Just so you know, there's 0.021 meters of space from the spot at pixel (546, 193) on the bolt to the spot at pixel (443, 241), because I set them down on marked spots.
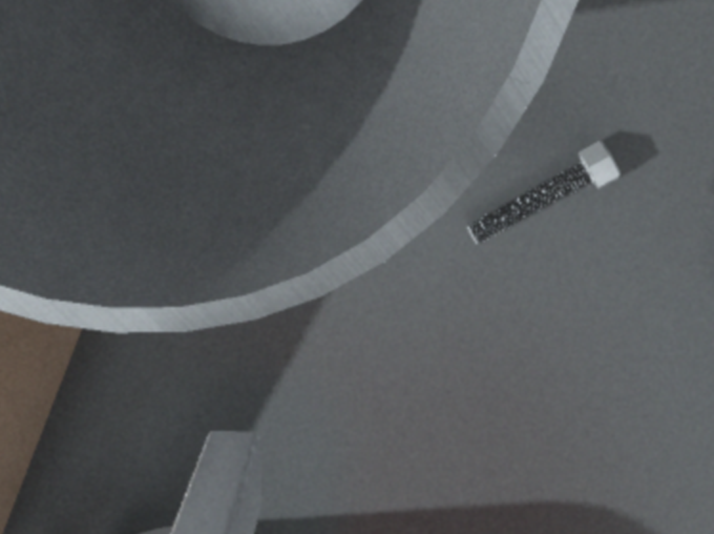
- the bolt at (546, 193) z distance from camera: 0.125 meters
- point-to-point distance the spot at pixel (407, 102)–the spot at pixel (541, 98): 0.065 meters
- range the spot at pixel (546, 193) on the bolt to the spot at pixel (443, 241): 0.021 meters
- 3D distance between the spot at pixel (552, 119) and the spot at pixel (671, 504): 0.094 meters
